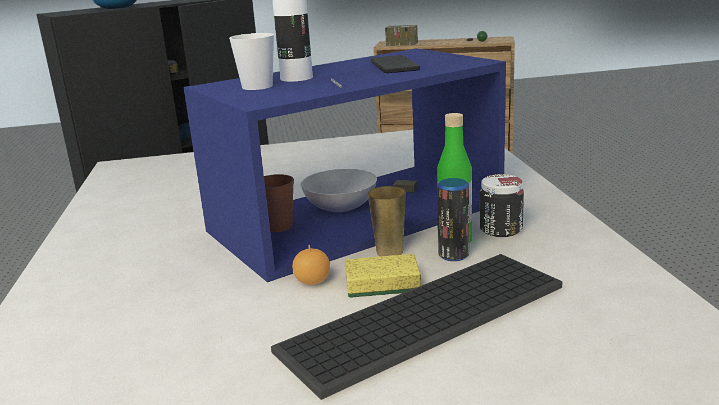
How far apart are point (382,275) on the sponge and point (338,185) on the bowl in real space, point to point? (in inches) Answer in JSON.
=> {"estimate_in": 16.3}
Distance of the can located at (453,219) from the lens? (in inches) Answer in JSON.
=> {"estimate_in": 44}
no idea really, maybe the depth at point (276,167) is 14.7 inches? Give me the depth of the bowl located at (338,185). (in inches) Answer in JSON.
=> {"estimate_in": 56.2}
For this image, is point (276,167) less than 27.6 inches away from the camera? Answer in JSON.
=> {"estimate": false}
